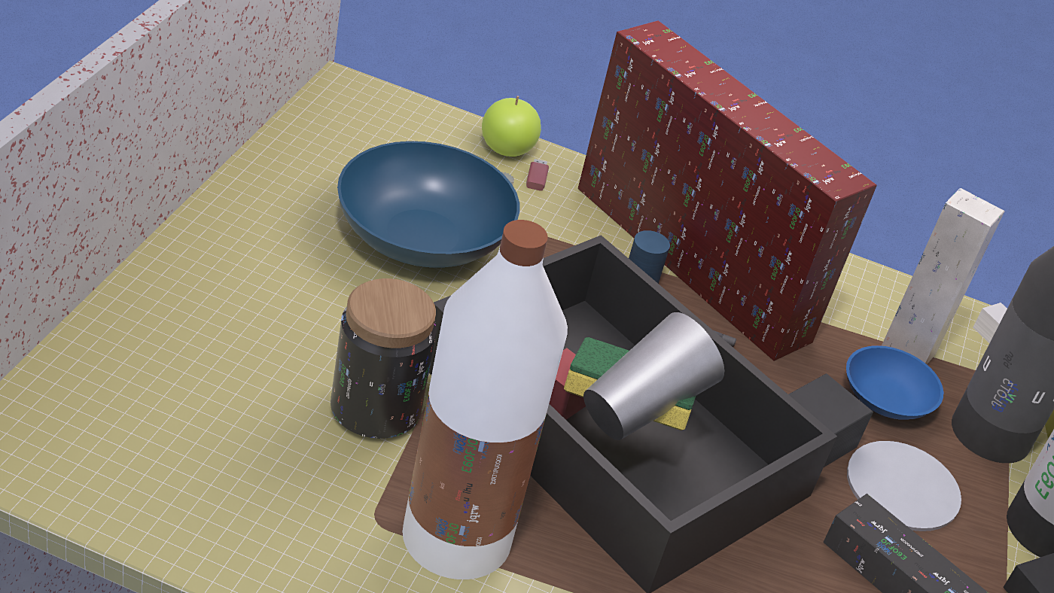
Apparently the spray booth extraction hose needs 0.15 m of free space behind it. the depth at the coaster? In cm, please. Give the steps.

Real span ≈ 10.2 cm
Edge pixels: (853, 453), (957, 513)
Span in the image = √((957 - 853)² + (513 - 453)²) = 120 px
Focal length ≈ 1510 px
Distance = focal length · real span / span in the image = 1510 · 10.2 / 120 = 128.3 cm
